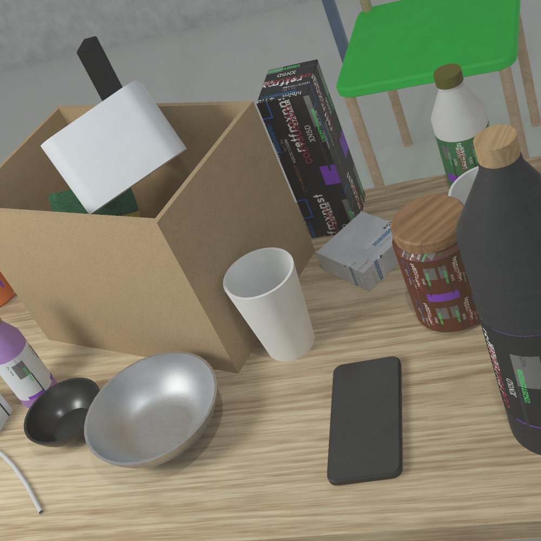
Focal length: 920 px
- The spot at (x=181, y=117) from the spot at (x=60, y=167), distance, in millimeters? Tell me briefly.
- Just about 163 millimetres.
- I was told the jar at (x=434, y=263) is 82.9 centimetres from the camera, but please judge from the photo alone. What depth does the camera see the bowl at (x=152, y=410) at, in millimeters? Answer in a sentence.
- The bowl at (x=152, y=410) sits about 1012 millimetres away.
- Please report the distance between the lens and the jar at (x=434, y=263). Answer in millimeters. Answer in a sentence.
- The depth is 883 millimetres.
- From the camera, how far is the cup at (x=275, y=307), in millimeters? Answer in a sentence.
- I'd estimate 941 millimetres.
